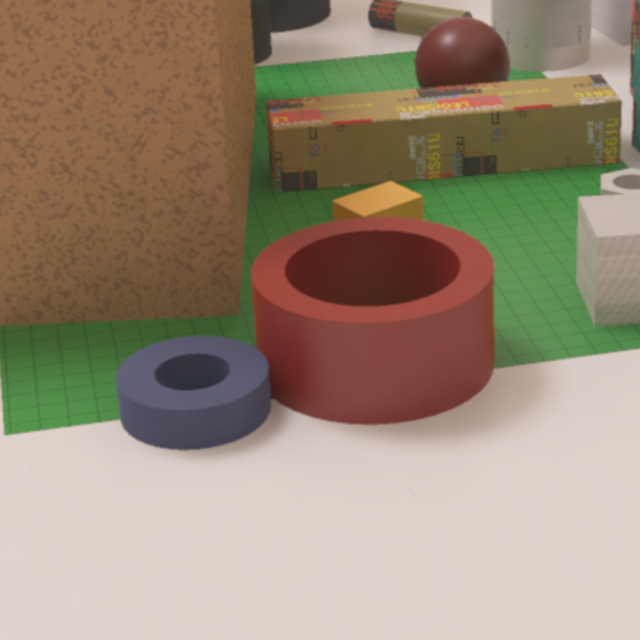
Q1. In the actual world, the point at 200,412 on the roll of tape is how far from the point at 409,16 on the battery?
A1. Going straight from the point at 200,412 on the roll of tape to the point at 409,16 on the battery covers 52.5 cm.

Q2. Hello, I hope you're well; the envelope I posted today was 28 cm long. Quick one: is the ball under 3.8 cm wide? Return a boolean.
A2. false

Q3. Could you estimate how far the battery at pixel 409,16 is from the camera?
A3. The distance between the lens and the battery at pixel 409,16 is 118.8 cm.

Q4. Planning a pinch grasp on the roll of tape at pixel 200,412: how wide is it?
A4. The roll of tape at pixel 200,412 measures 6.1 cm across.

